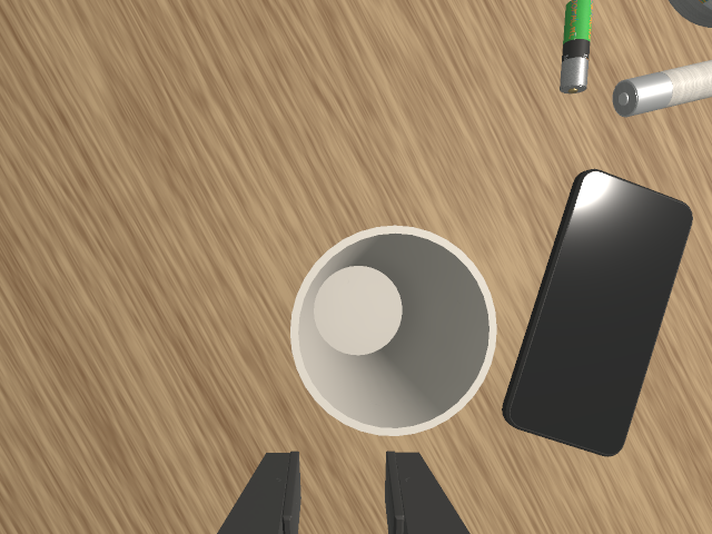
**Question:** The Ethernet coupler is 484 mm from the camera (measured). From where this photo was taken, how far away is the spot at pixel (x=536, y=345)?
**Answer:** 293 mm

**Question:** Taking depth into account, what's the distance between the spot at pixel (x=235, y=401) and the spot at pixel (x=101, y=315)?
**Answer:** 85 mm

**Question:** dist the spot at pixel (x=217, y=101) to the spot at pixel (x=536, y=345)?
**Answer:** 225 mm

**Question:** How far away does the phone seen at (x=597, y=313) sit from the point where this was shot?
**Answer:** 299 mm

